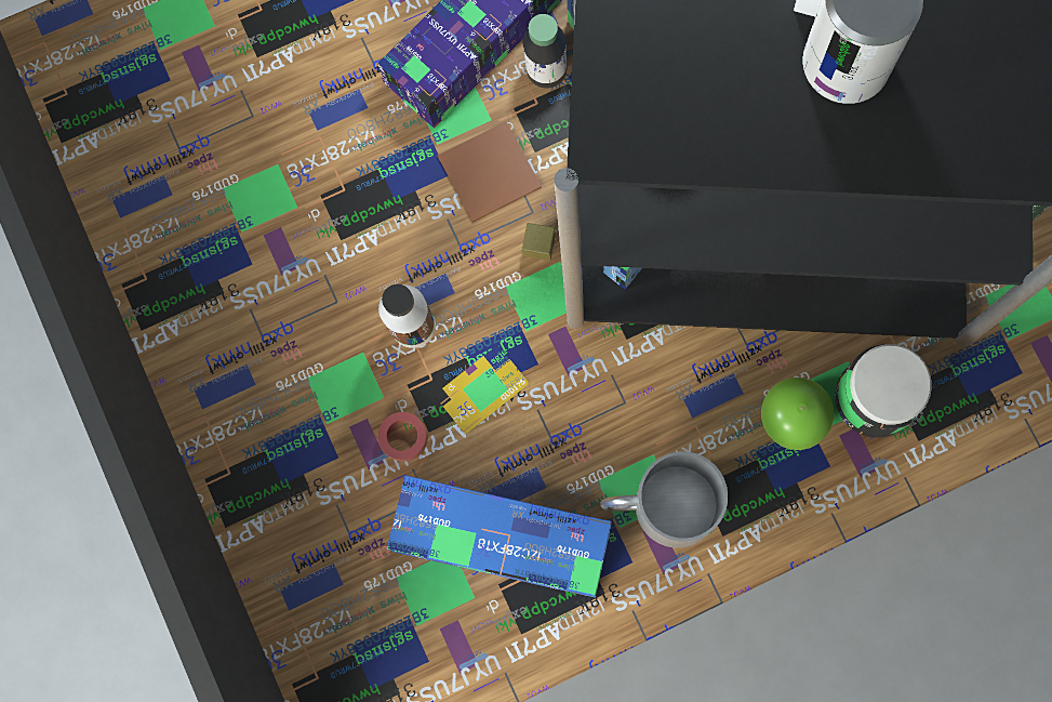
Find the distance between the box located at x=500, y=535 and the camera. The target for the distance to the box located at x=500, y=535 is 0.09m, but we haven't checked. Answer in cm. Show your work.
Physical size ≈ 21.0 cm
Edges: (396, 513), (602, 559)
Apparent size = √((602 - 396)² + (559 - 513)²) = 211 px
Focal length ≈ 1510 px
Depth = focal length · physical size / apparent size = 1510 · 21.0 / 211 = 150.3 cm
